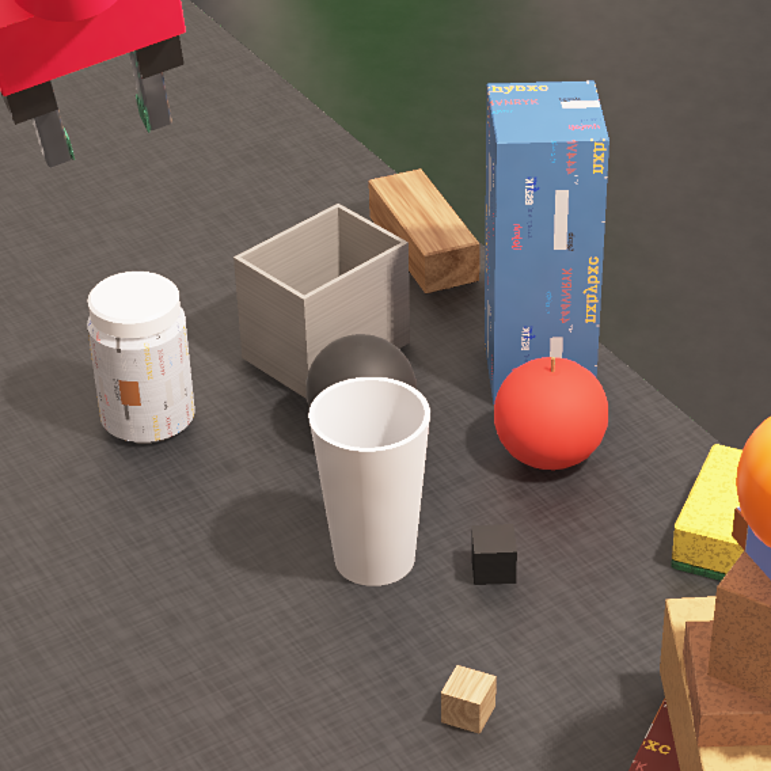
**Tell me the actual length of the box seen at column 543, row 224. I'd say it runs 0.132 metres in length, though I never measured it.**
About 0.176 metres, I think.

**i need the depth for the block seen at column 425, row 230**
Somewhere near 1.463 metres.

